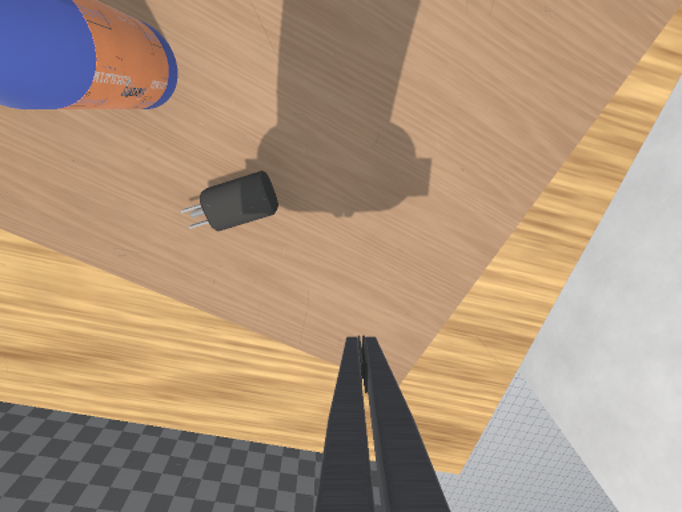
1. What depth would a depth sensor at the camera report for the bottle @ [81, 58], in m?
0.151 m
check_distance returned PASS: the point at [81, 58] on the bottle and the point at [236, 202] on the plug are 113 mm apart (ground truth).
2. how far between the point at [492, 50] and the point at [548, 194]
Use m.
0.119 m
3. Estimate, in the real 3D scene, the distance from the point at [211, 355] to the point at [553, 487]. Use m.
1.765 m
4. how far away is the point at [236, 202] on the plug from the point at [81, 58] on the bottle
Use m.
0.113 m
